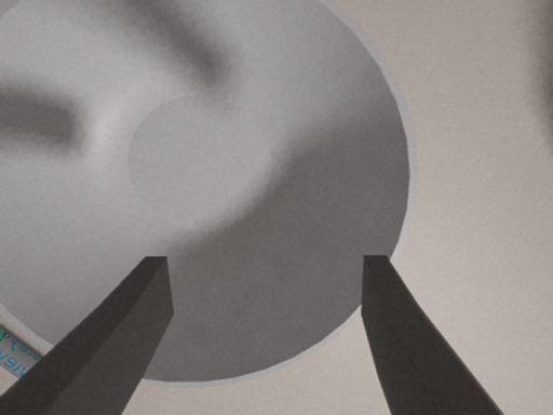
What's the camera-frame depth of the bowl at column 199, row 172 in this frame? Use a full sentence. The bowl at column 199, row 172 is at a depth of 7.2 inches.
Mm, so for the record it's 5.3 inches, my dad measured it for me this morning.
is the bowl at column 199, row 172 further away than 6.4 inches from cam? No
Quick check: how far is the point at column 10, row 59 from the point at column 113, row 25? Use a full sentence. Measured point to point, the point at column 10, row 59 and the point at column 113, row 25 are 1 inch apart.
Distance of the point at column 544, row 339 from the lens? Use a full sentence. The point at column 544, row 339 is at a depth of 7.4 inches.
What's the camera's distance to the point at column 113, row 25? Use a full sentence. The point at column 113, row 25 has a depth from the camera of 4 inches.
